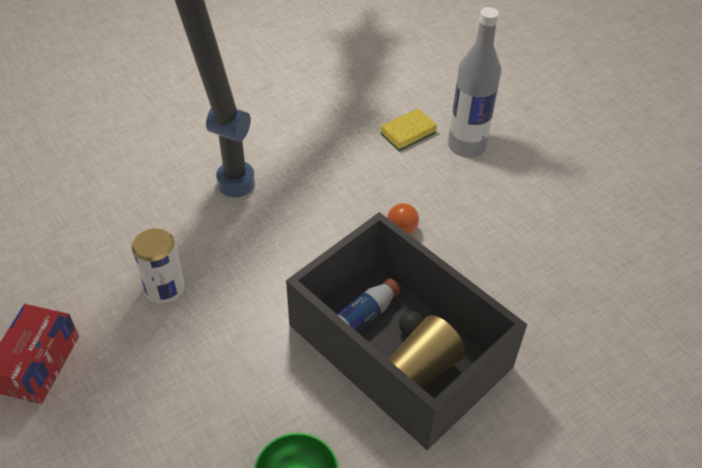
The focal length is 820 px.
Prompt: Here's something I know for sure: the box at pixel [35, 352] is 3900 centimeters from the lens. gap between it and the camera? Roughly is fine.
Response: About 120 centimeters, going by the photo. Is 3900 centimeters a typo?

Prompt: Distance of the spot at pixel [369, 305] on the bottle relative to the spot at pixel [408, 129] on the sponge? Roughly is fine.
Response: 44 centimeters

